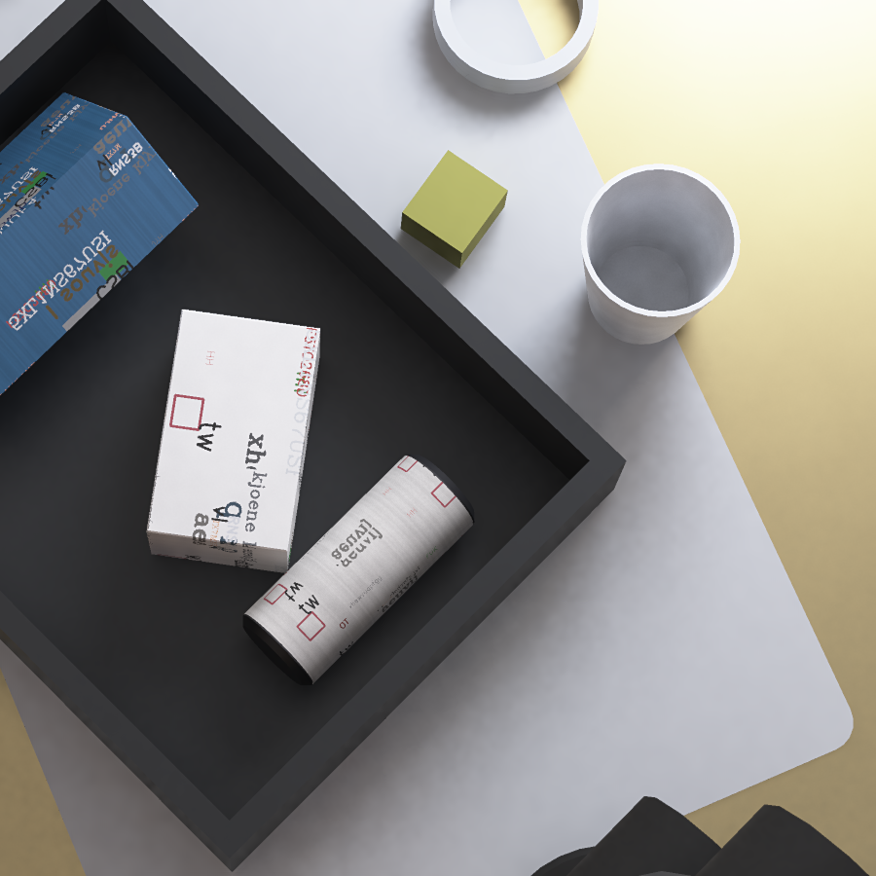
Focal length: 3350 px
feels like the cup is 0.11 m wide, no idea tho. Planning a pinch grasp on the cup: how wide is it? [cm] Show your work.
Distance ≈ 181.4 cm
Edge pixels: (589, 303), (718, 189)
Size in the image = √((718 − 589)² + (303 − 189)²) = 172 px
Physical size = distance × size in the image / focal length = 181.4 × 172 / 3350 = 9.3 cm
